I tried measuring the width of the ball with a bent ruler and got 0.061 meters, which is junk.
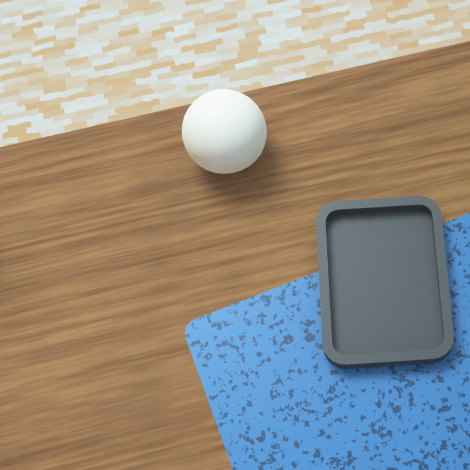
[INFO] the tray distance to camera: 0.69 meters.
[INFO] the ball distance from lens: 0.677 meters.
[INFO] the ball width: 0.055 meters.
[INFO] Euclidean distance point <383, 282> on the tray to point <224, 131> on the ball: 0.144 meters.
